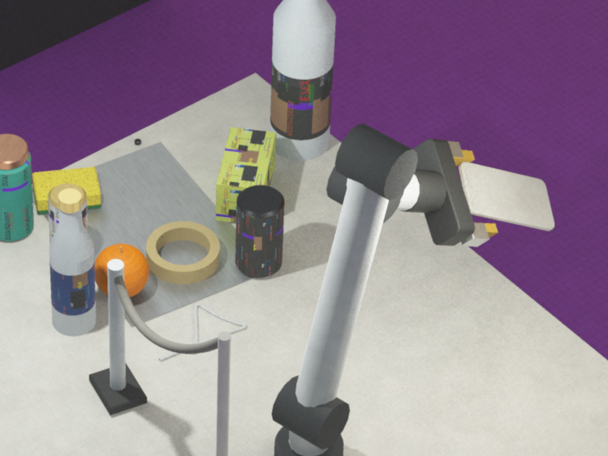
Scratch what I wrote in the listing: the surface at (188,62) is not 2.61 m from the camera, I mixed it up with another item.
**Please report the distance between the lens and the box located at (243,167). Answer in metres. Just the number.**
3.88

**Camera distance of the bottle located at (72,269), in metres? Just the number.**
3.64

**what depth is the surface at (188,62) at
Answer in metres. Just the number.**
5.5

